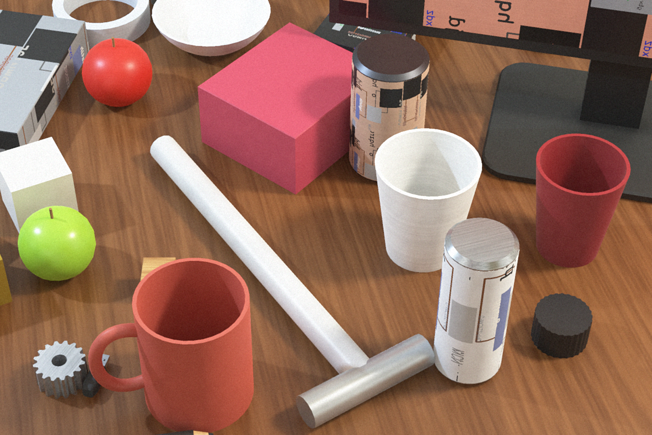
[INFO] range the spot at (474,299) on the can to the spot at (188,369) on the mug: 20.9 cm
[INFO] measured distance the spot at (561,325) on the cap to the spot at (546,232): 9.7 cm
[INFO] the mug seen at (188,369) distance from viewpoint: 89.8 cm
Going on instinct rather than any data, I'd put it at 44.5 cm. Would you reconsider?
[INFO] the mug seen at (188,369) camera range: 89.8 cm
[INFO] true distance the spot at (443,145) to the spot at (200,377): 29.8 cm
